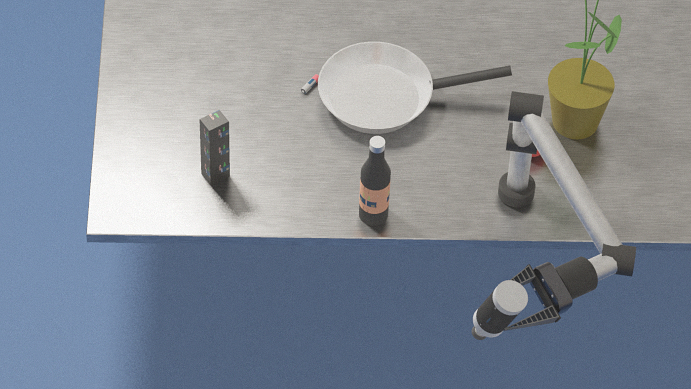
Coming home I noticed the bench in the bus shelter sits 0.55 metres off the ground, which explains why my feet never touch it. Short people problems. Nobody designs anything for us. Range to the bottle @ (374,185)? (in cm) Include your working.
Real span ≈ 5.9 cm
Opposite edges: (360, 179), (390, 181)
Apparent span = √((390 − 360)² + (181 − 179)²) = 30 px
Focal length ≈ 2540 px
Depth = focal length × real span ÷ apparent span = 2540 × 5.9 ÷ 30 = 499.5 cm
